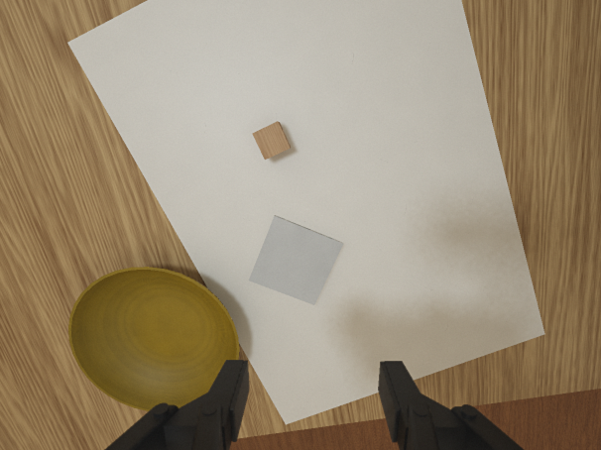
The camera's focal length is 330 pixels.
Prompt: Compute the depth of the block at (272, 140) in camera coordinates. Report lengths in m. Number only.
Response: 0.321

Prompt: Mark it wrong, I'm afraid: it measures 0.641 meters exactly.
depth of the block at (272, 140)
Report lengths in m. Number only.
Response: 0.641

